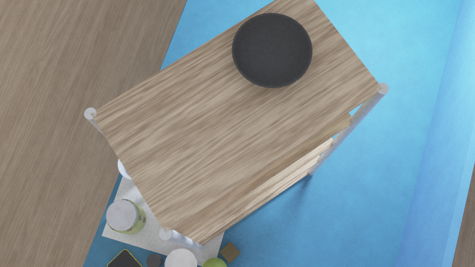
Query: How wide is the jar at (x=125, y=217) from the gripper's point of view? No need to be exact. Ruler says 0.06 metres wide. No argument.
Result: 0.06 metres
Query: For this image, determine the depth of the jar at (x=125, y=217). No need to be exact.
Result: The camera is 0.95 metres from the jar at (x=125, y=217).
